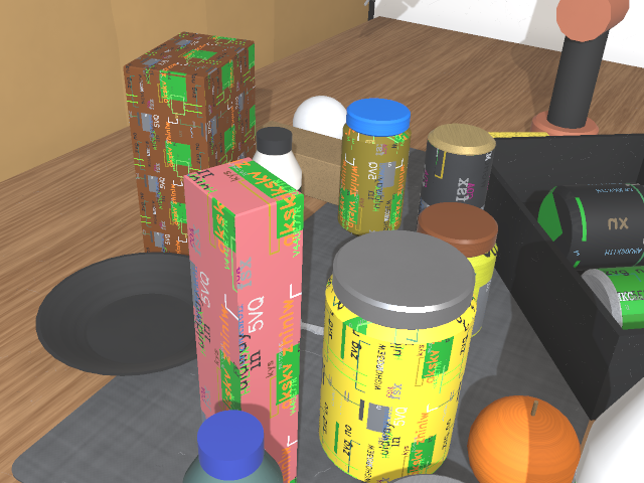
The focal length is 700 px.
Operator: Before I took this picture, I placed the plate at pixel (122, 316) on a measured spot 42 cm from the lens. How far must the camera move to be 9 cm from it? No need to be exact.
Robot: 33 cm
